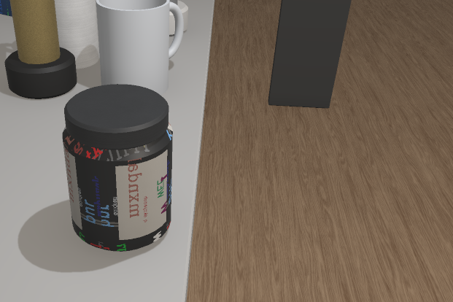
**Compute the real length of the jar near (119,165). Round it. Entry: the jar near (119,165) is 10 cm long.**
10 cm

